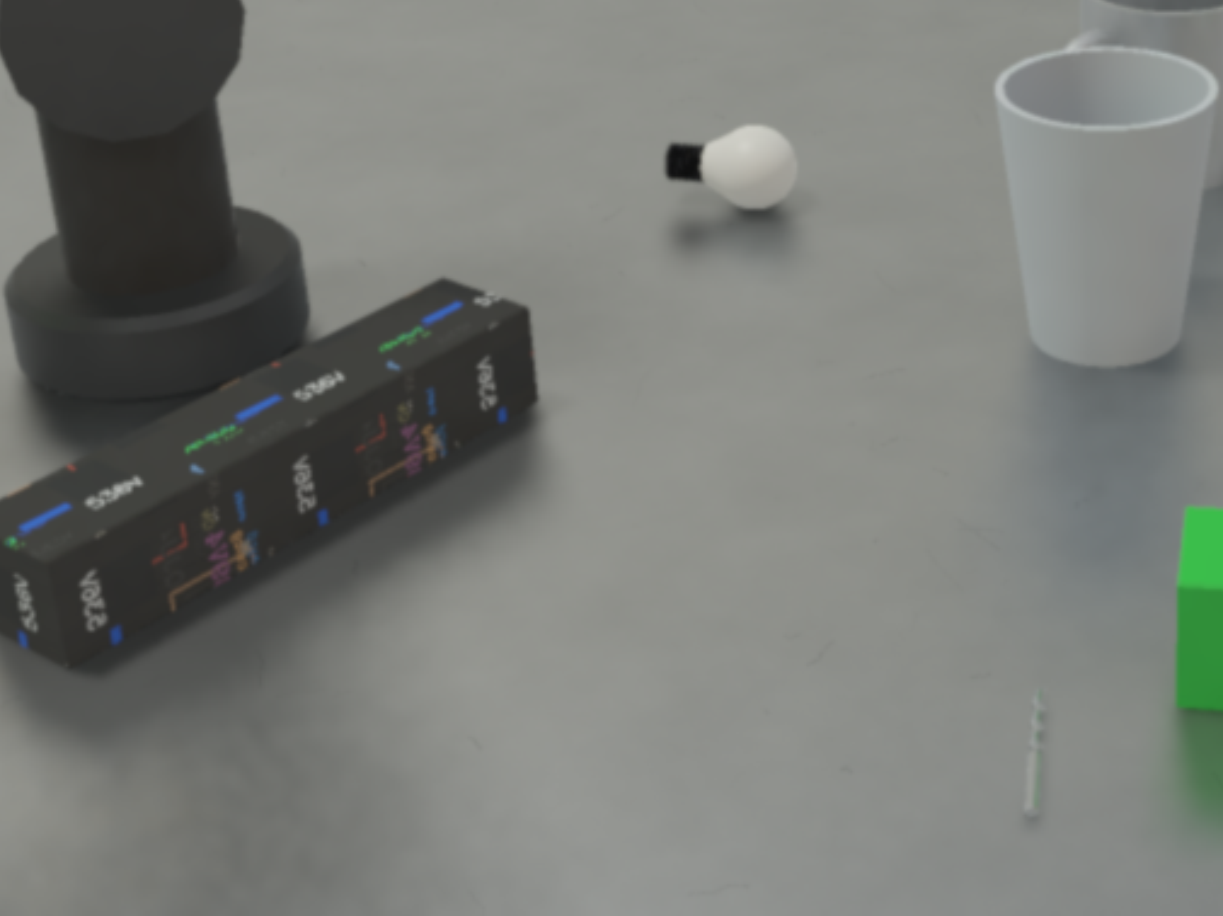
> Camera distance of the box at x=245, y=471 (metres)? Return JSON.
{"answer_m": 0.811}
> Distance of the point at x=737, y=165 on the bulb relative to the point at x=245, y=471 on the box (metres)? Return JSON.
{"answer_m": 0.297}
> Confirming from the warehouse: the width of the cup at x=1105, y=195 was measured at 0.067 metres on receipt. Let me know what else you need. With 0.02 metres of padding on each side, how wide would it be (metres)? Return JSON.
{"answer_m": 0.107}
